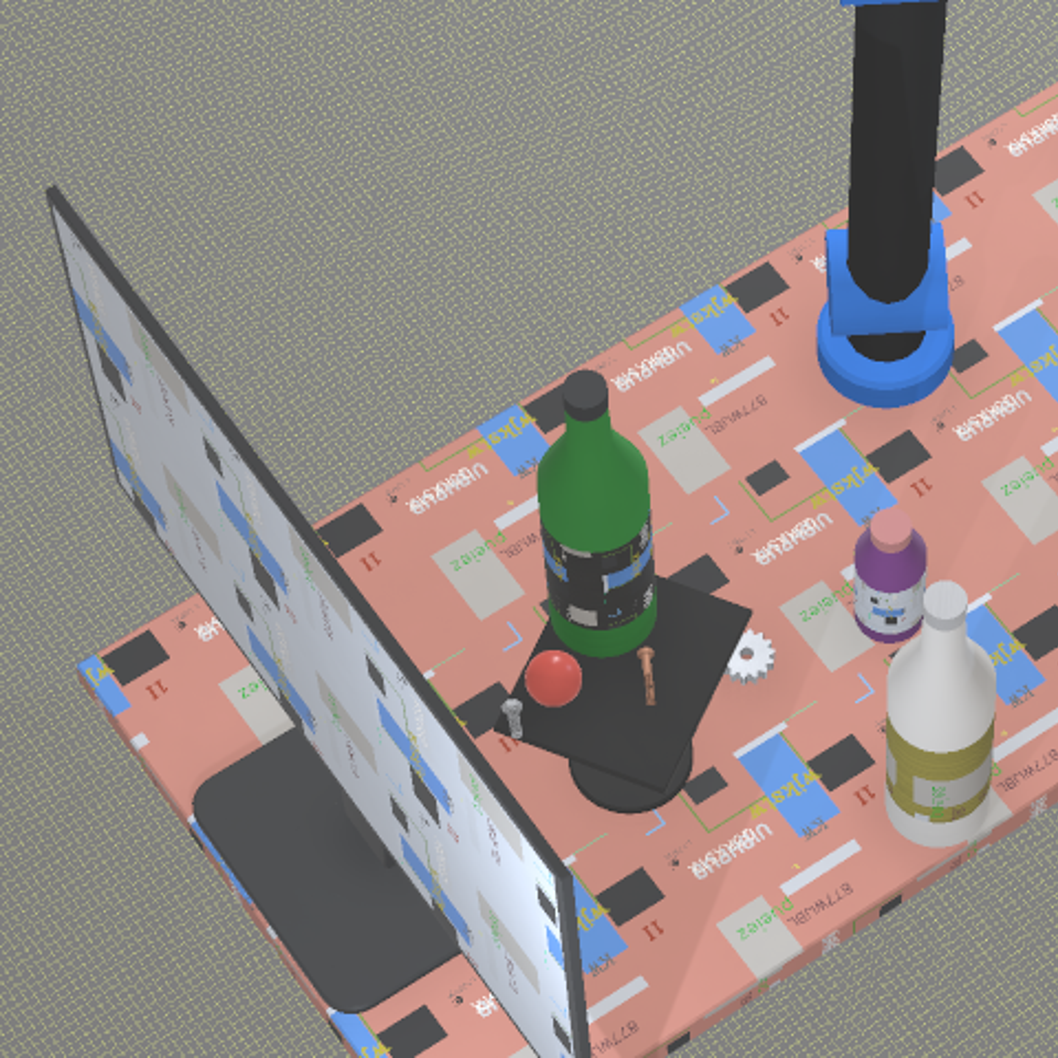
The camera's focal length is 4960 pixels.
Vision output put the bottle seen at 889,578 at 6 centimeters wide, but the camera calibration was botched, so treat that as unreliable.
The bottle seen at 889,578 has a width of 5 centimeters.
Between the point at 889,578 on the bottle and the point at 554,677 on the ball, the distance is 28 centimeters.
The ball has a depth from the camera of 345 centimeters.
